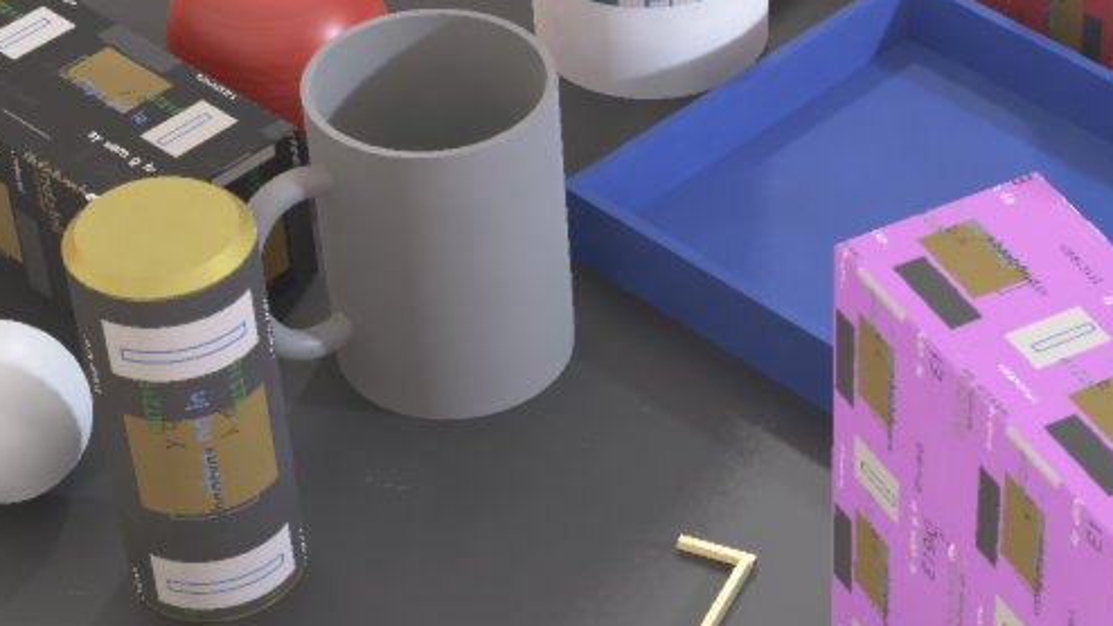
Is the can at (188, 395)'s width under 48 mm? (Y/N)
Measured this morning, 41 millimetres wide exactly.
Y.
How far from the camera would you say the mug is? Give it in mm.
735
